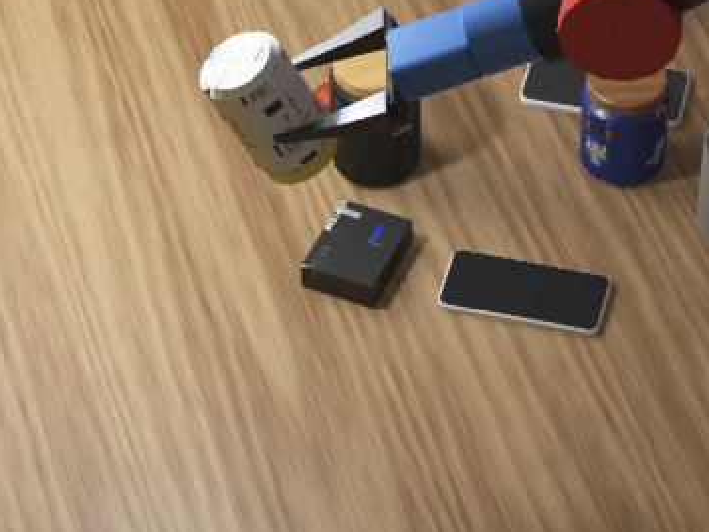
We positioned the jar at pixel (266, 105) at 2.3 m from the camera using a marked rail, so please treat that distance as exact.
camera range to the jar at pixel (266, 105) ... 2.3 m
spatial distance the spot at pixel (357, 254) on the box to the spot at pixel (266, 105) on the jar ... 0.42 m
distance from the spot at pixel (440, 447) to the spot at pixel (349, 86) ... 0.35 m
